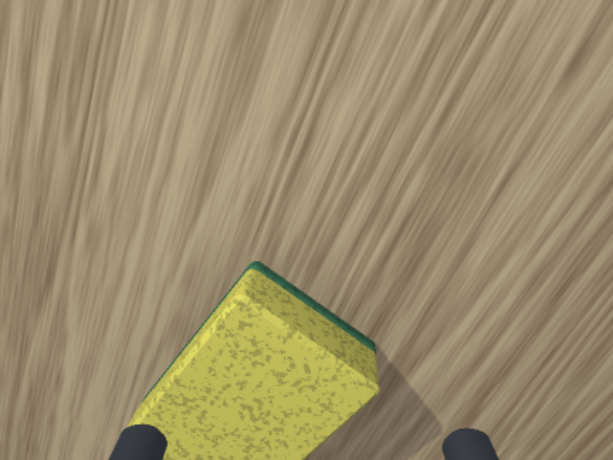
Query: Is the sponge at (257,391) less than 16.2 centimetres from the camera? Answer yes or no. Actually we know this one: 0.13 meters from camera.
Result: yes
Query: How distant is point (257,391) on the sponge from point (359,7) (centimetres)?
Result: Straight line: 11.4 centimetres.
